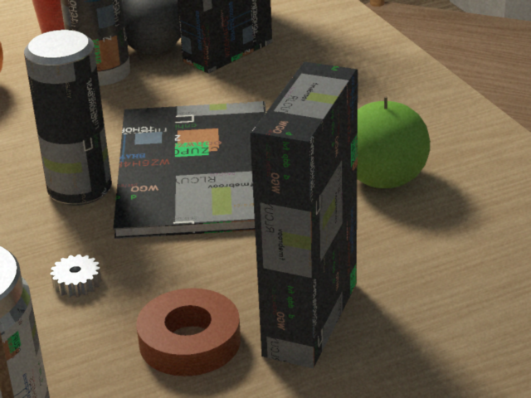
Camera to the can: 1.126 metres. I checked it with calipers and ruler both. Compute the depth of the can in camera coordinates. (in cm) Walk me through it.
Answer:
Depth = 112.6 cm (from the question)
There's nothing to calculate: the depth is 112.6 cm.
